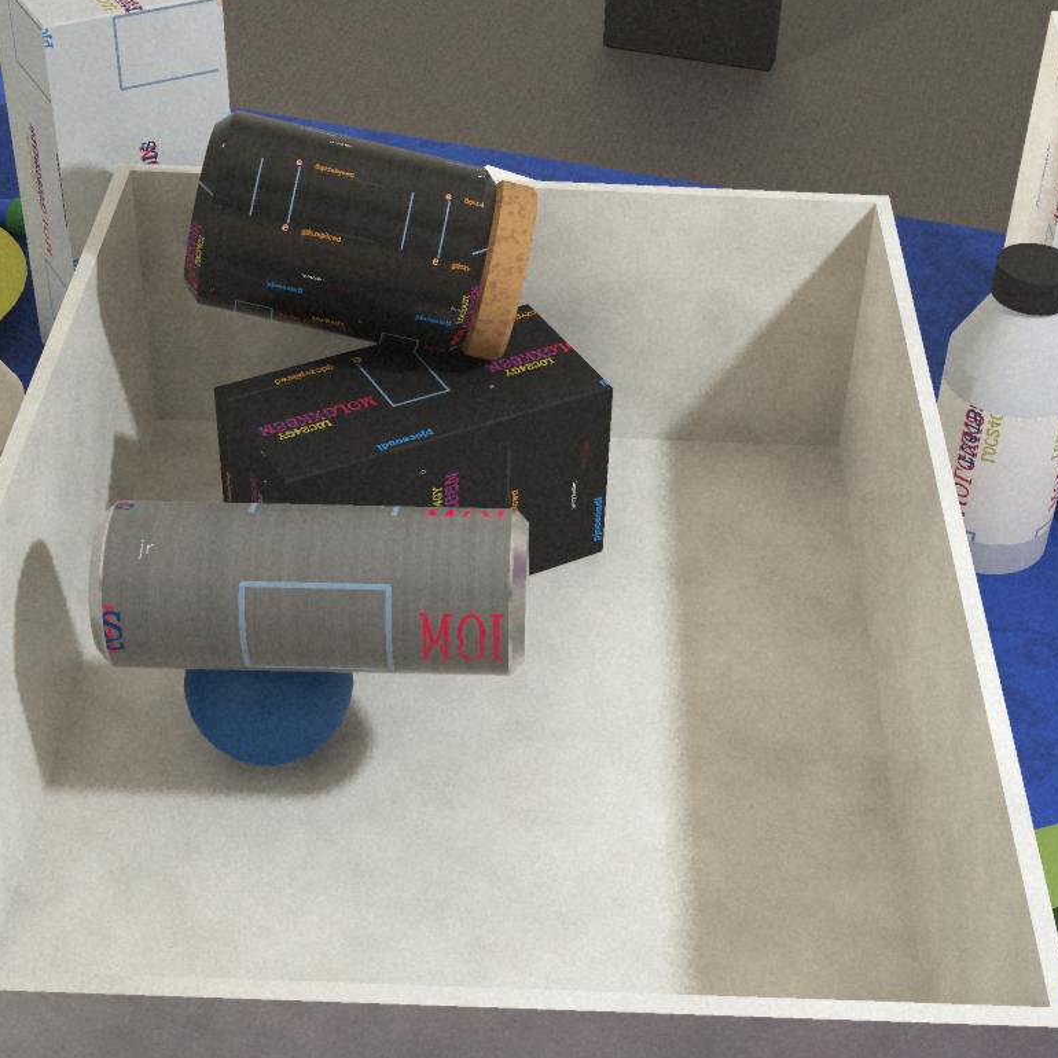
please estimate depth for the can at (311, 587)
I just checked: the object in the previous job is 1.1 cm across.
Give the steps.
True size ≈ 5.2 cm
Endpoints: (306, 671), (310, 505)
Size in the image = √((310 - 306)² + (671 - 505)²) = 166 px
Focal length ≈ 2000 px
Depth = focal length × true size / size in the image = 2000 × 5.2 / 166 = 62.7 cm
